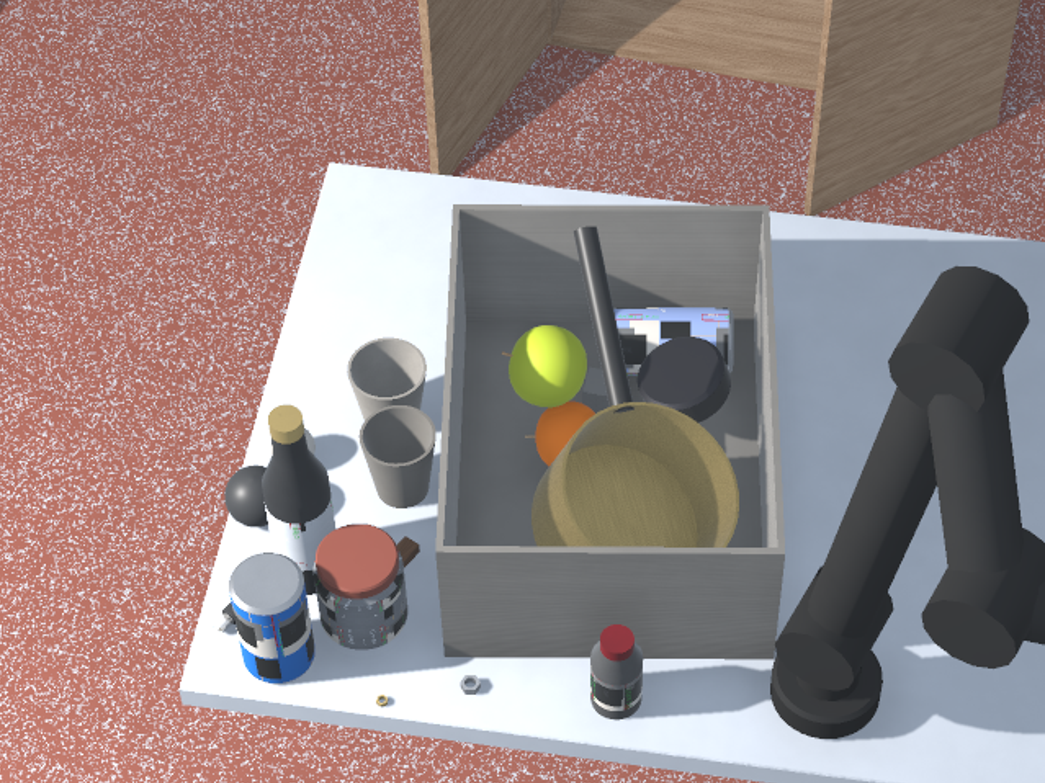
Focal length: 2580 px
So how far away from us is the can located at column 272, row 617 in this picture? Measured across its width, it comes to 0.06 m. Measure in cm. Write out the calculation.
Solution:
Physical size ~ 6.0 cm (given)
Edge pixels: (236, 625), (308, 610)
Size in pixels = sqrt((308 - 236)**2 + (625 - 610)**2) = 74 px
Distance from the camera = focal length * physical size / size in pixels = 2580 * 6.0 / 74 = 209.2 cm
